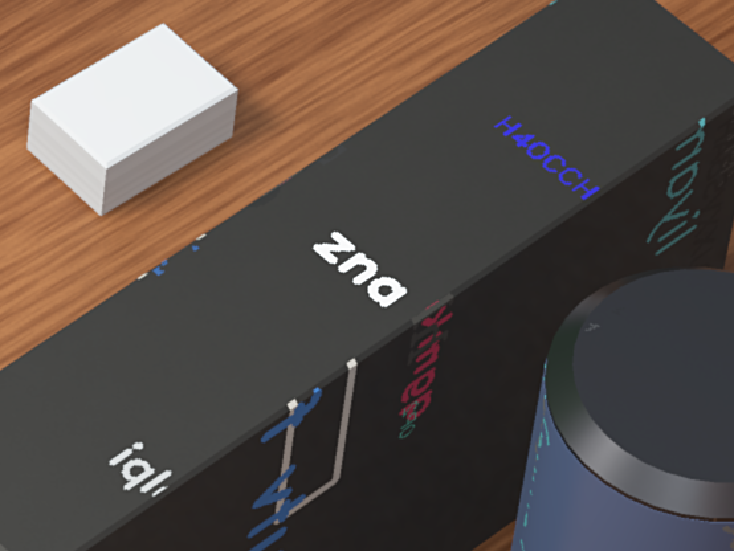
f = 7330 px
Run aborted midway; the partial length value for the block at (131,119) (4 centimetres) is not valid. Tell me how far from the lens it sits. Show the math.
True span ≈ 3.6 cm
Edges: (49, 168), (213, 69)
Span in pixels = sqrt((213 - 49)^2 + (168 - 69)^2) = 192 px
Depth = focal length * true span / span in pixels = 7330 * 3.6 / 192 = 137.4 cm
